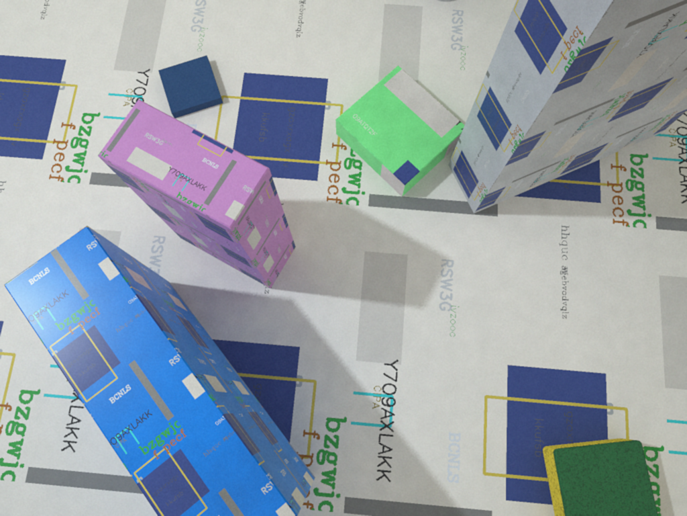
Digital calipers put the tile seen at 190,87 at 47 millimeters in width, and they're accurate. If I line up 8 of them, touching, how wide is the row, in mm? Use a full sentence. Going by the figure you gave, it's 376 millimeters.
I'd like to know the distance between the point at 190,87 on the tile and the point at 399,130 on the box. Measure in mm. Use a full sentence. The point at 190,87 on the tile and the point at 399,130 on the box are 199 millimeters apart.
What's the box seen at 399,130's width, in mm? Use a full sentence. The width of the box seen at 399,130 is 89 millimeters.
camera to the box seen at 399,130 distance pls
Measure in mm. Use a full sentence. The box seen at 399,130 has a depth from the camera of 490 millimeters.
